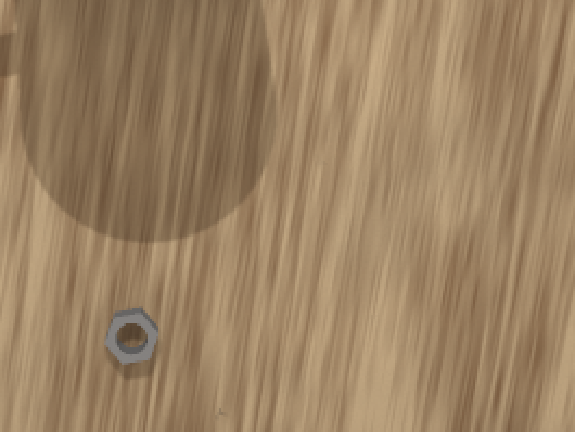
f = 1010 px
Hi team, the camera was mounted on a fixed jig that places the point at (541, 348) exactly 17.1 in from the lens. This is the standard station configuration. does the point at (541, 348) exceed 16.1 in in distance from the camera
yes
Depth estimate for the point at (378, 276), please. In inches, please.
Depth: 16.6 in.
